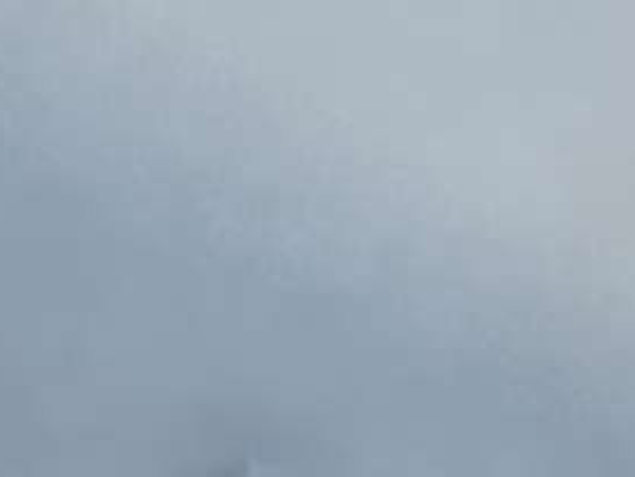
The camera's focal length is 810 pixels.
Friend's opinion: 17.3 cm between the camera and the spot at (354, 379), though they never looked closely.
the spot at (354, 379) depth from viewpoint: 11 cm.
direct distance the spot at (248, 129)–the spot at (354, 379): 3.6 cm.
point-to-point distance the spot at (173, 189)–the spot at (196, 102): 1.2 cm.
